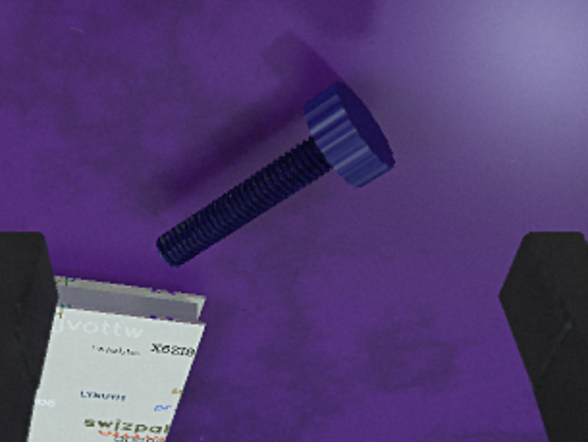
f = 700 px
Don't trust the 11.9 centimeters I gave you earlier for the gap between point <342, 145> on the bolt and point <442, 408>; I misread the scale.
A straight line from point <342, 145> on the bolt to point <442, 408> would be 12.5 centimeters long.
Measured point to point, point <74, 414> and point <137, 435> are 2 centimeters apart.
